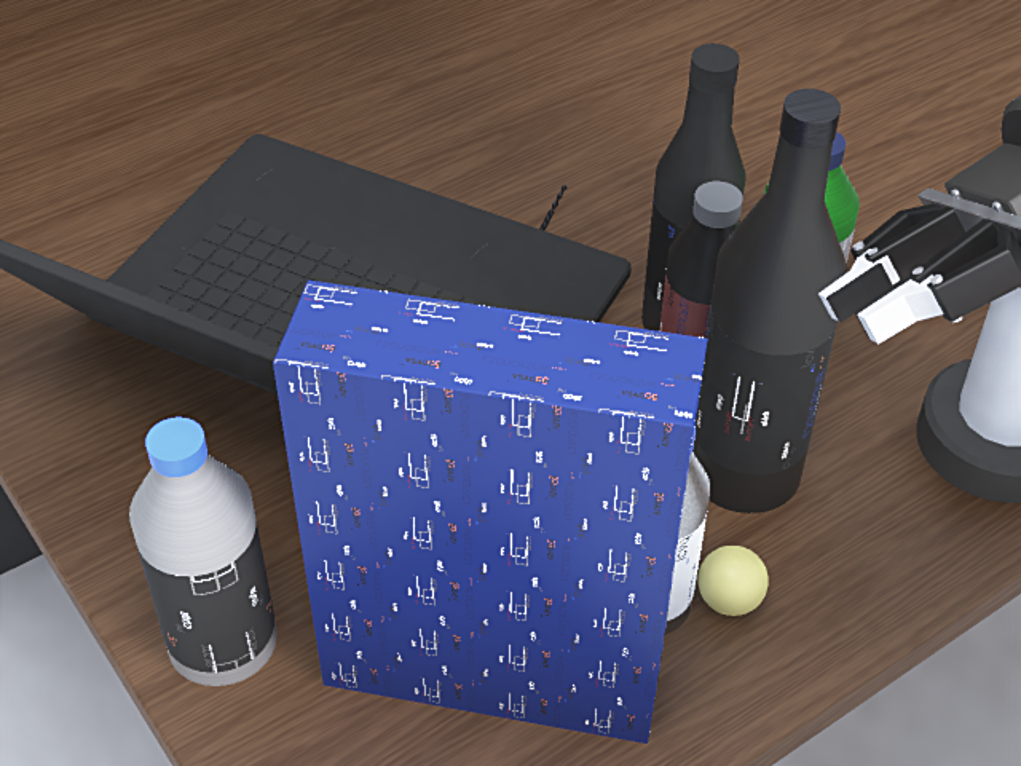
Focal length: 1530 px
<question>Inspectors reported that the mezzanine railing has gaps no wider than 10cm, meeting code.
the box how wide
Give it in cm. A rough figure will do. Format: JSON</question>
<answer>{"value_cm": 19}</answer>
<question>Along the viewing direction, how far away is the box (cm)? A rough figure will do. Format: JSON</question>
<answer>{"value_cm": 75}</answer>
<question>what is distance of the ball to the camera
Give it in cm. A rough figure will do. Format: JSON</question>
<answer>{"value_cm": 92}</answer>
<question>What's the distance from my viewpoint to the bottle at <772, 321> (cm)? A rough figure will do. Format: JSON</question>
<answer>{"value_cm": 87}</answer>
